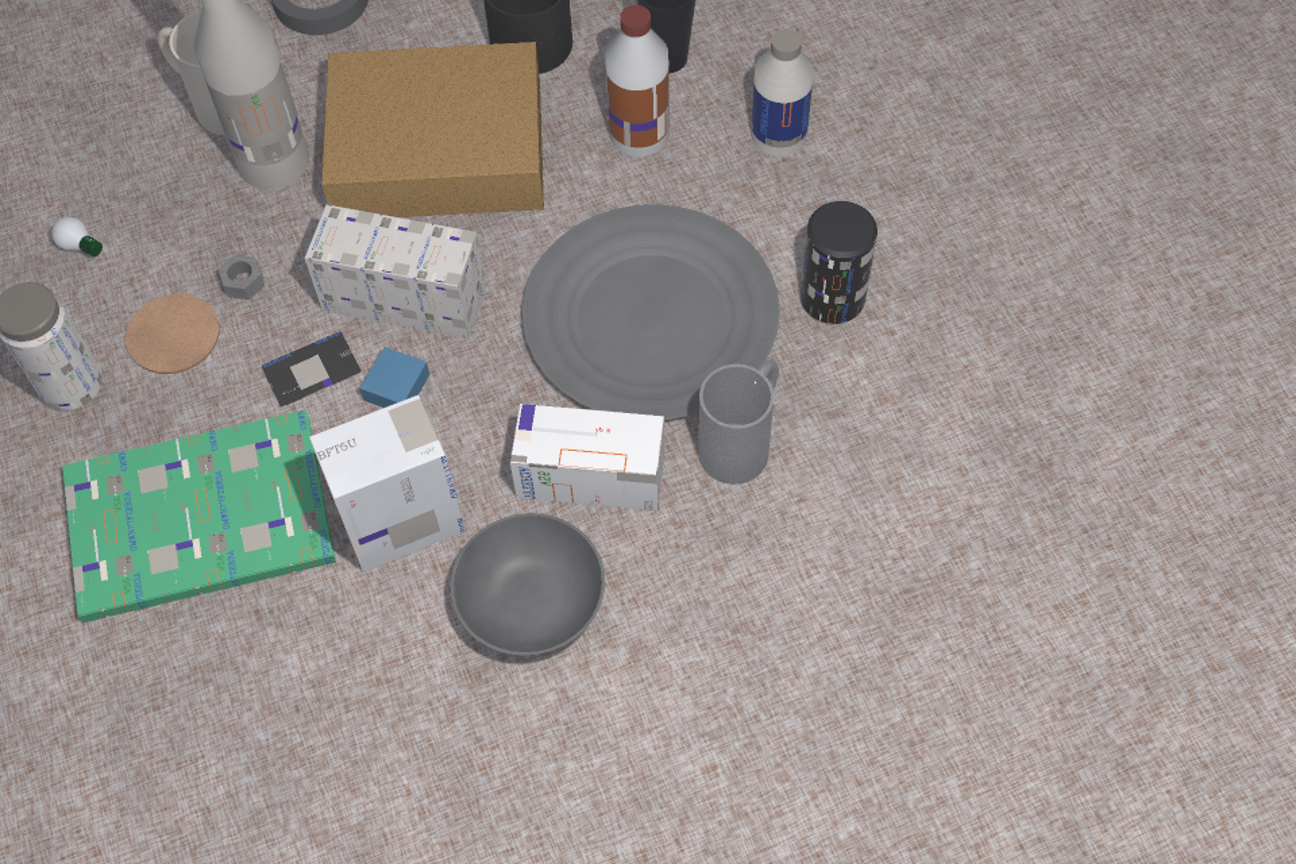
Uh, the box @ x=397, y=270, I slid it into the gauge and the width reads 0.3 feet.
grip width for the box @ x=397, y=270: 0.3 feet.
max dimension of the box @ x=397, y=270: 0.5 feet.
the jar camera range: 4.2 feet.
